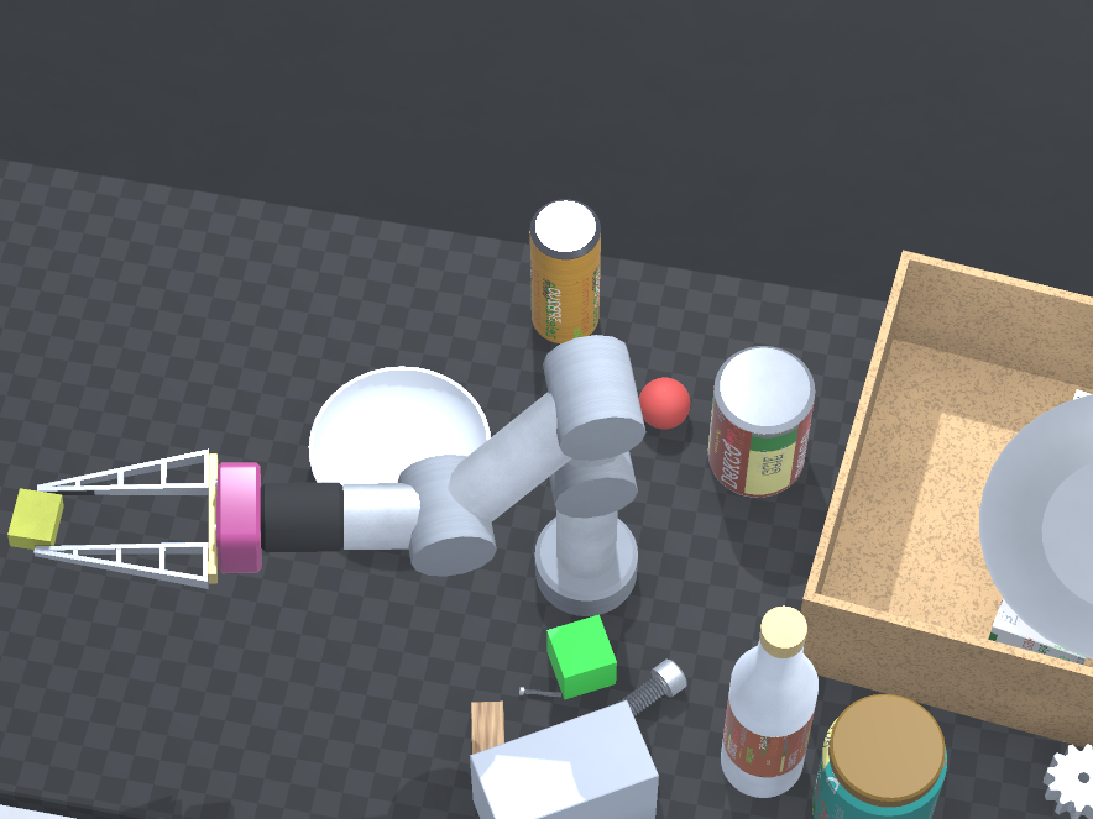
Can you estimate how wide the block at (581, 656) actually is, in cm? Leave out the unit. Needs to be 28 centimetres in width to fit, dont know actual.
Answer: 4
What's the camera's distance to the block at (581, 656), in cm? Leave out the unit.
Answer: 204
